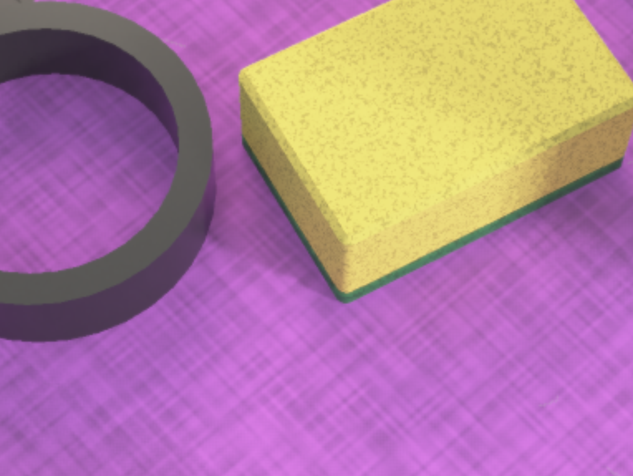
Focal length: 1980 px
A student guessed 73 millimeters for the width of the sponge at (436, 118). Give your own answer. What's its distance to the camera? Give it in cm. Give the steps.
Actual size ~ 7.0 cm
Endpoints: (383, 3), (496, 229)
Size in pixels = sqrt((496 - 383)**2 + (229 - 3)**2) = 253 px
Depth = focal length * actual size / size in pixels = 1980 * 7.0 / 253 = 54.8 cm
